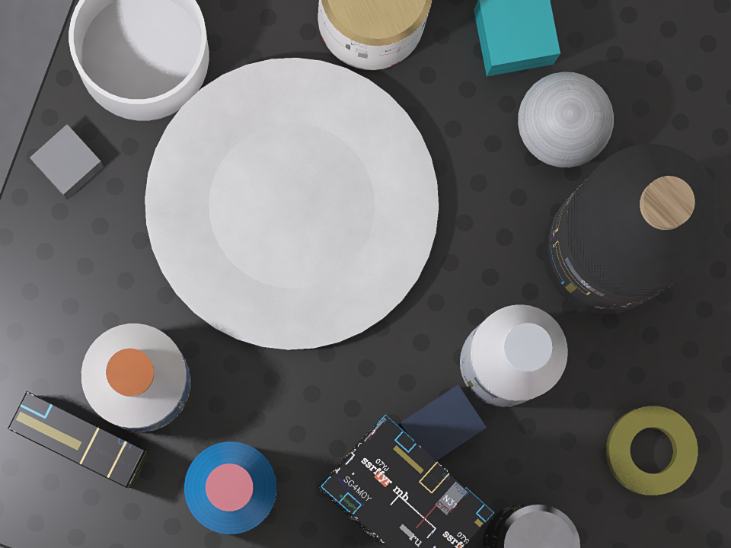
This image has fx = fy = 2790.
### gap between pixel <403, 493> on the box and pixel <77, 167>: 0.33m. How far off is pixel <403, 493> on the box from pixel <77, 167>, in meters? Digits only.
0.33

